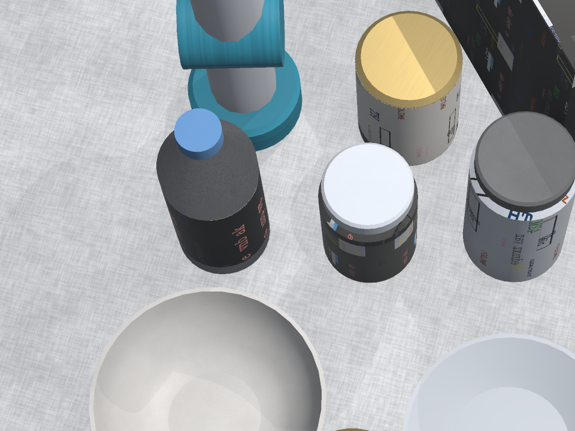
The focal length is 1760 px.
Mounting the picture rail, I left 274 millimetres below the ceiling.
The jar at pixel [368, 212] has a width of 65 millimetres.
